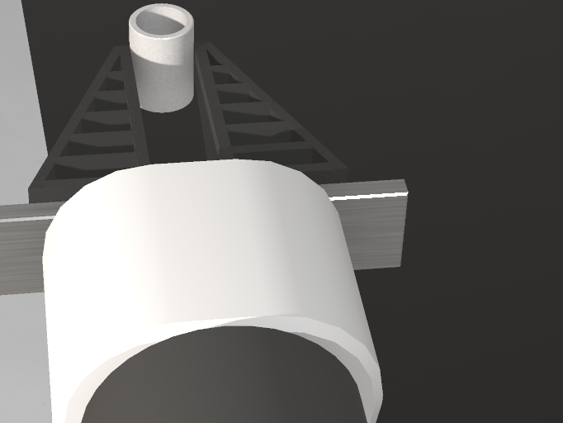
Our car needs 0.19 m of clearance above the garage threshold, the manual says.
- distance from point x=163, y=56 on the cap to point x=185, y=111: 0.367 m
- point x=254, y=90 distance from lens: 0.442 m
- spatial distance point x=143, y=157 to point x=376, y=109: 0.418 m
